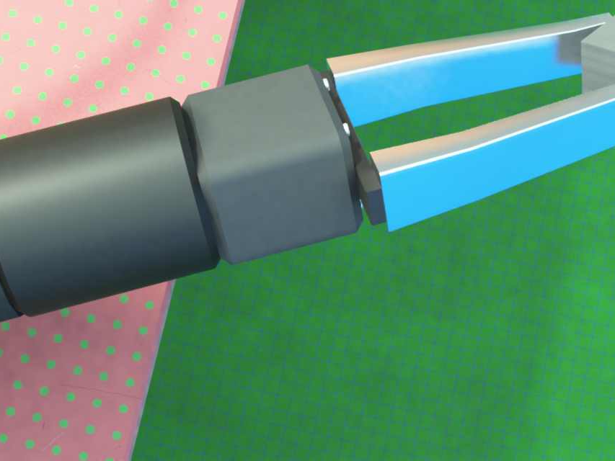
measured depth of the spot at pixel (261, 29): 121.9 cm
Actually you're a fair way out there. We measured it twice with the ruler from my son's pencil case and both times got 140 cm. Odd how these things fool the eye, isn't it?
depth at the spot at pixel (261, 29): 140 cm
